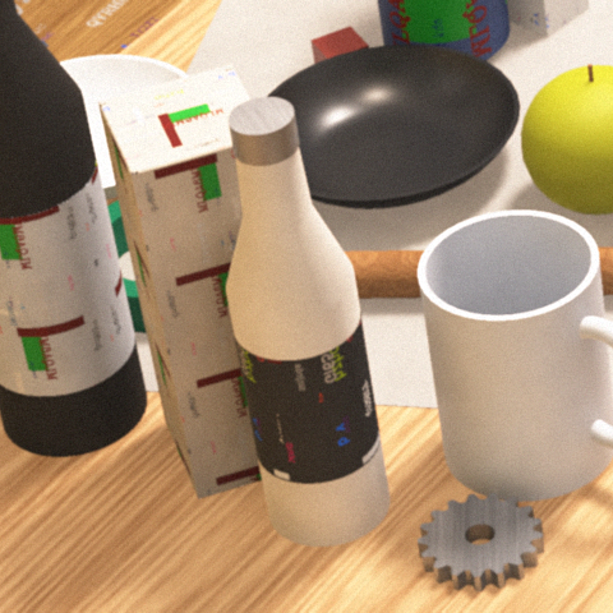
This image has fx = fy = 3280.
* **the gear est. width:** 6 centimetres
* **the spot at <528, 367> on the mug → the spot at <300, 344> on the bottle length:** 11 centimetres
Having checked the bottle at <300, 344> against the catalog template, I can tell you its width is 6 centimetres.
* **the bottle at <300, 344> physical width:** 6 centimetres
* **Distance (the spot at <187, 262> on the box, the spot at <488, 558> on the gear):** 20 centimetres
